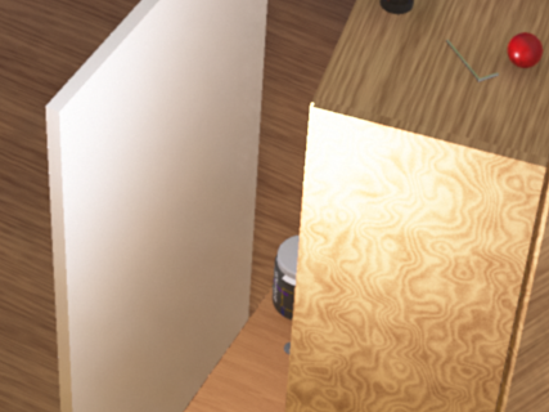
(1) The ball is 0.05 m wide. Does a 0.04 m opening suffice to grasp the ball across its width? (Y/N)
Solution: N
